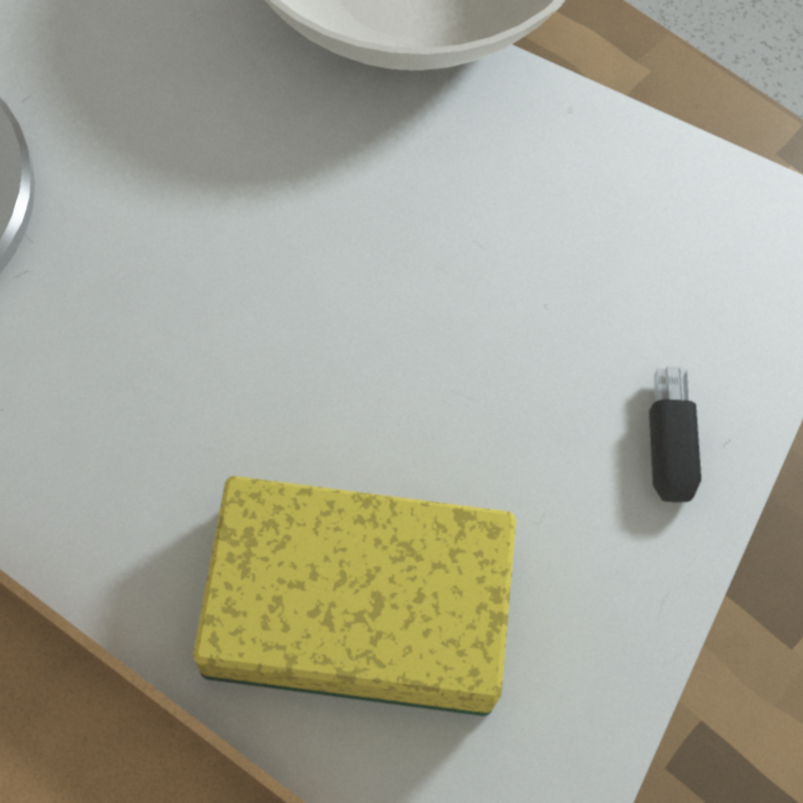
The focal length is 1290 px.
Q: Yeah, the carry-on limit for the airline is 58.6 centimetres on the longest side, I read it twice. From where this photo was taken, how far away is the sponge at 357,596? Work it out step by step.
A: Actual span ≈ 7.1 cm
Endpoints: (344, 696), (370, 493)
Apparent span = √((370 - 344)² + (696 - 493)²) = 205 px
Distance = focal length · actual span / apparent span = 1290 · 7.1 / 205 = 44.7 cm
